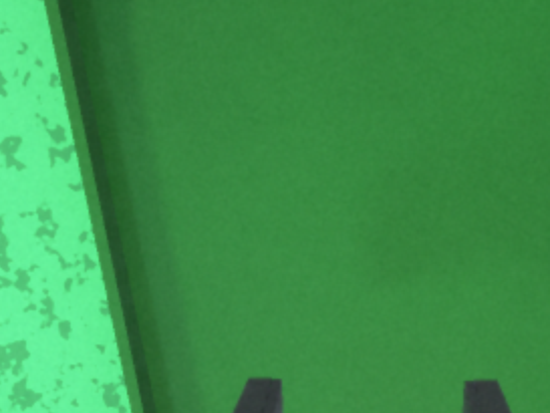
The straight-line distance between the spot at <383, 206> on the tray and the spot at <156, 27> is 8 cm.
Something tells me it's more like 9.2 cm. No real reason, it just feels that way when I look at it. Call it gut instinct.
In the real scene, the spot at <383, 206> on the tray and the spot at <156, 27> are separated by 8 cm, point to point.
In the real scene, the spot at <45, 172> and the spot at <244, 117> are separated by 5.8 cm, point to point.
